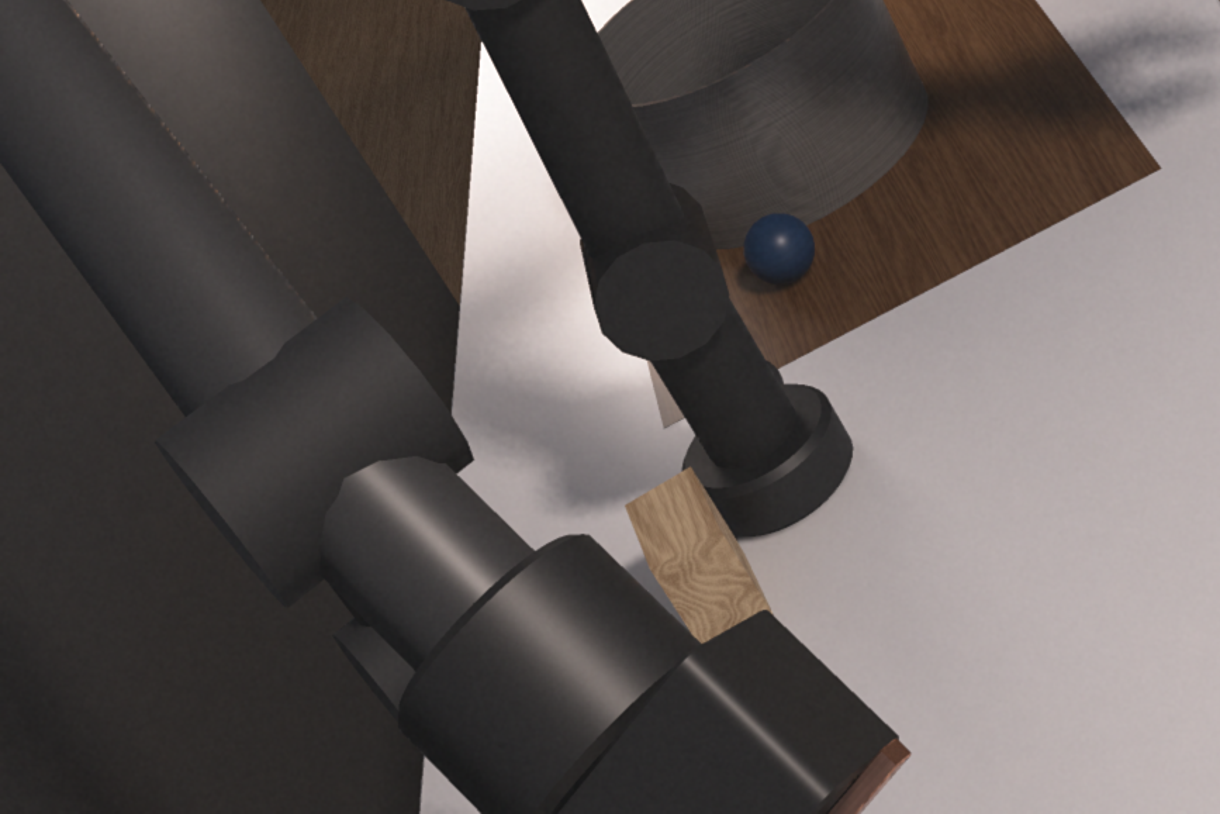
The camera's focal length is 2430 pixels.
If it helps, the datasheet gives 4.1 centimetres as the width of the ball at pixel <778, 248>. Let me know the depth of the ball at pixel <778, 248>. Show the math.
Actual span ≈ 4.1 cm (your figure)
Opposite edges: (745, 248), (814, 248)
Apparent span = 814 − 745 = 69 px
Depth = focal length × actual span / apparent span = 2430 × 4.1 / 69 = 144.4 cm
